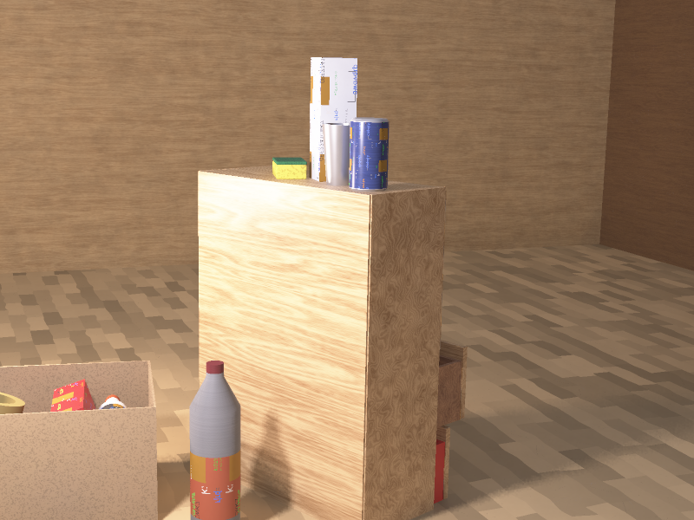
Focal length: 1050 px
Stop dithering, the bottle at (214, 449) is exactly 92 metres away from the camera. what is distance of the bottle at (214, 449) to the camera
About 1.79 metres, going by the photo. Is 92 metres a typo?

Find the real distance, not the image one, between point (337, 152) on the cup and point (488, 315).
1.79 metres

